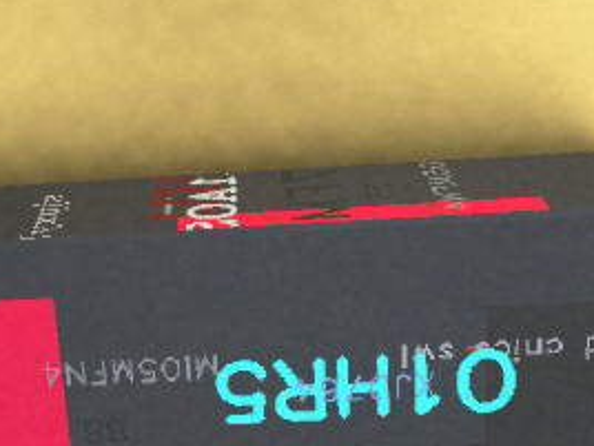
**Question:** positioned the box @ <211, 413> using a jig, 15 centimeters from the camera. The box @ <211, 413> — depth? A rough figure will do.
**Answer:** 15 centimeters

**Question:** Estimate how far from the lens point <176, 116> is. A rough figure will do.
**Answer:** 16 centimeters

